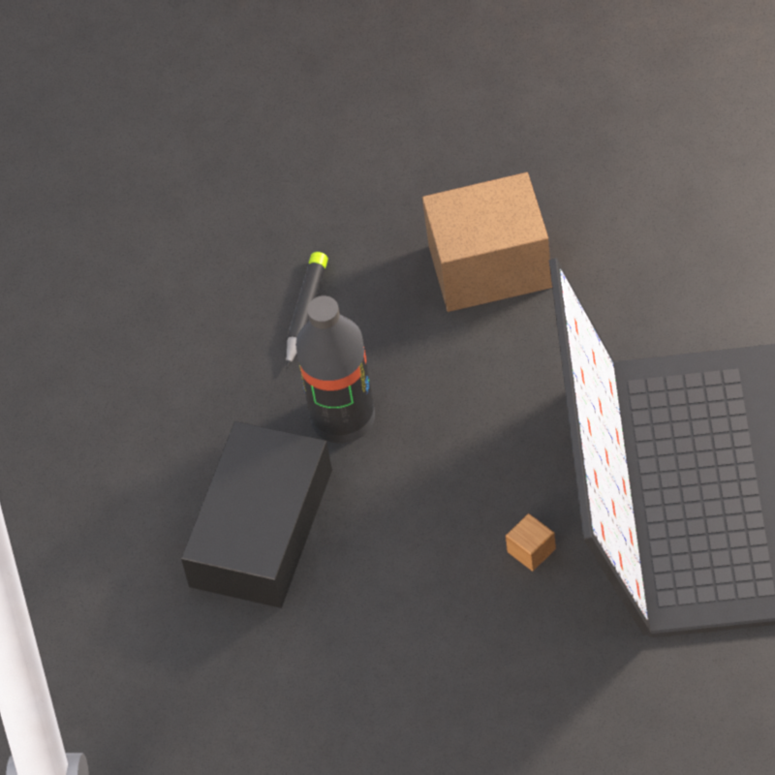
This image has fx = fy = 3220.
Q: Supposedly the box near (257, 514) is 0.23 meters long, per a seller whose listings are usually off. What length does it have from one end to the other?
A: 0.17 meters.
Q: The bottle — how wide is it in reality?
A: 0.06 meters.
